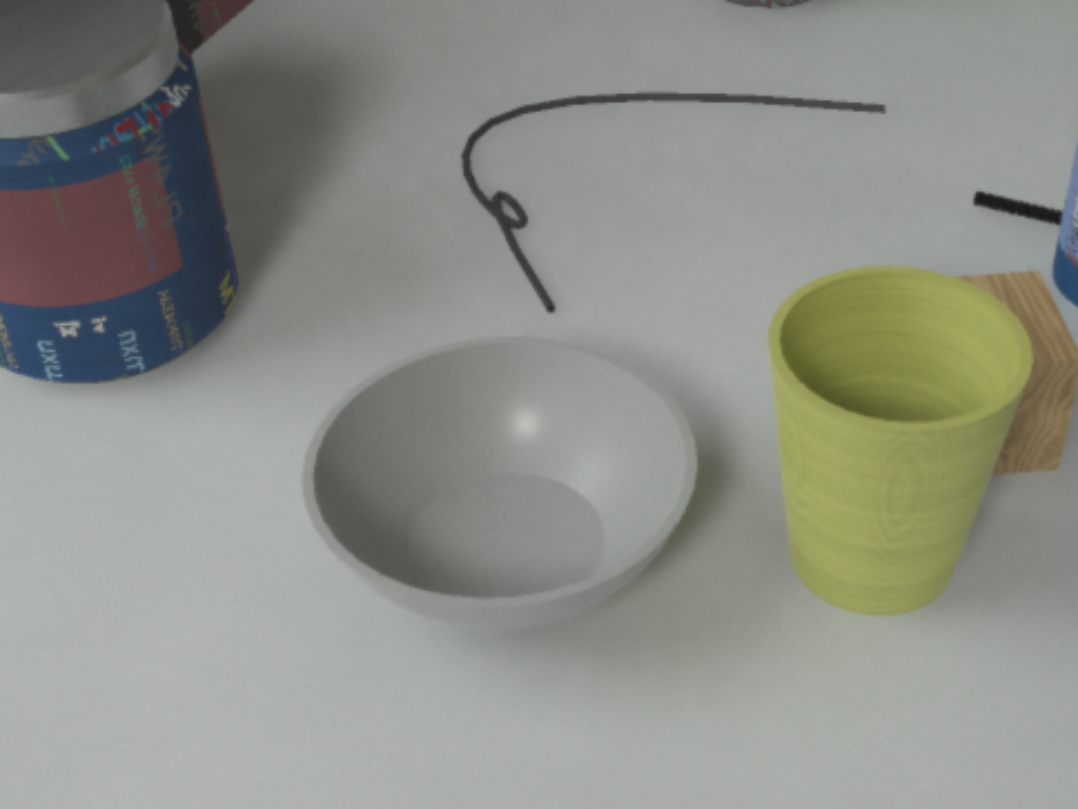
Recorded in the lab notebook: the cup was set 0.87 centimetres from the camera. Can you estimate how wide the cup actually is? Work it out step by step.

0.87 centimetres can't be right, so I'll go by the picture.
Depth ≈ 41.1 cm
Edge pixels: (773, 395), (990, 478)
Apparent span = √((990 − 773)² + (478 − 395)²) = 232 px
Focal length ≈ 1630 px
Real span = depth × apparent span / focal length = 41.1 × 232 / 1630 = 5.8 cm
